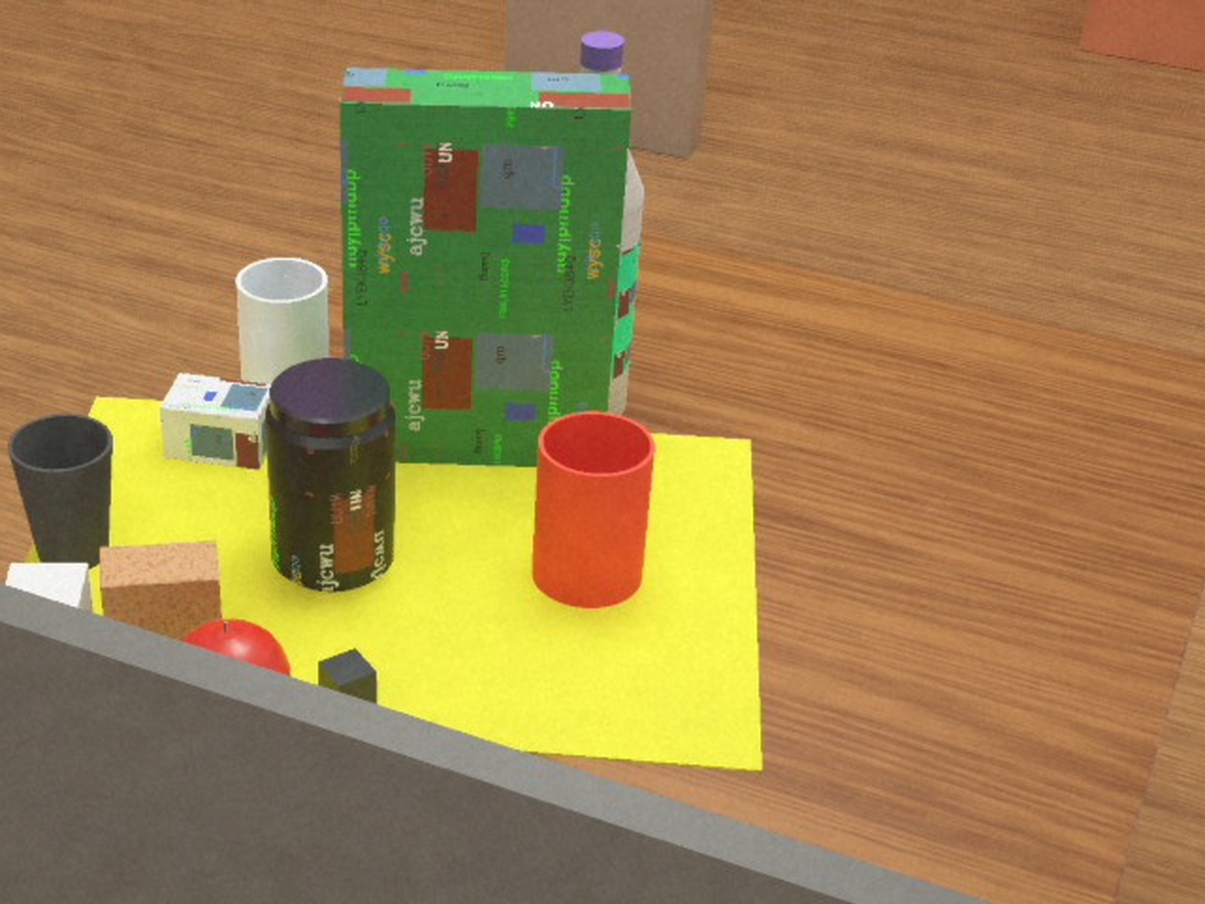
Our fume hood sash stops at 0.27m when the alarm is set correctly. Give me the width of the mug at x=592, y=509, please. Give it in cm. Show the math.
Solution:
Depth ≈ 136.5 cm
Opposite edges: (535, 505), (647, 515)
Apparent size = √((647 − 535)² + (515 − 505)²) = 112 px
Focal length ≈ 2020 px
True size = depth × apparent size / focal length = 136.5 × 112 / 2020 = 7.6 cm
